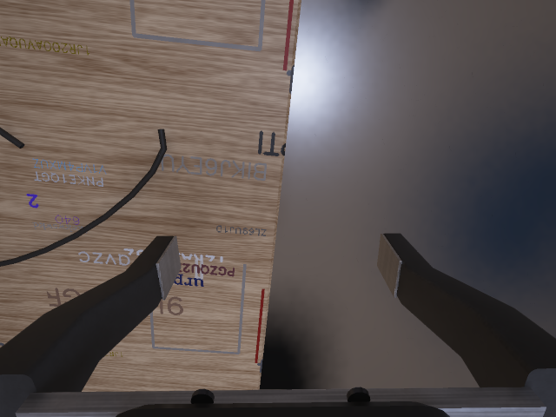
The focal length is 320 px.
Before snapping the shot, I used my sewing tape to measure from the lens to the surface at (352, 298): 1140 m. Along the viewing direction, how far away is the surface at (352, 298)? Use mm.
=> About 1140 mm, going by the photo. Is 1140 m a typo?
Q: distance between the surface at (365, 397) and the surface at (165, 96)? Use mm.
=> Approx. 206 mm
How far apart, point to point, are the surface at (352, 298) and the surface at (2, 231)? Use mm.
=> Approx. 1054 mm
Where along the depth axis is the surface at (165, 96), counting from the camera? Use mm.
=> Approx. 213 mm
